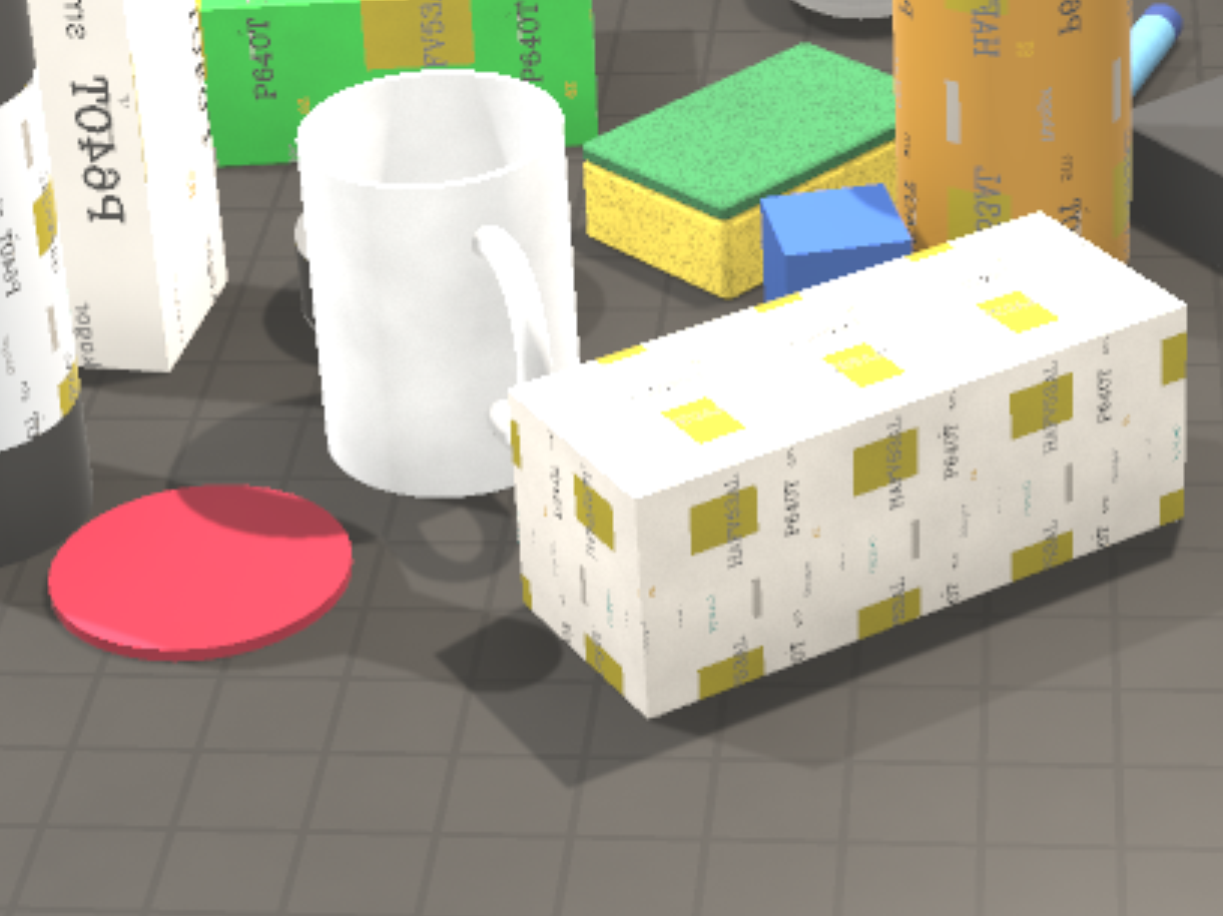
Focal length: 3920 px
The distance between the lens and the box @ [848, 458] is 110.2 centimetres.
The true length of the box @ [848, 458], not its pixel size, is 20.4 centimetres.
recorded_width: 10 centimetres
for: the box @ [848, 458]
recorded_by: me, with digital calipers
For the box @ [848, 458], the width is 10 centimetres.
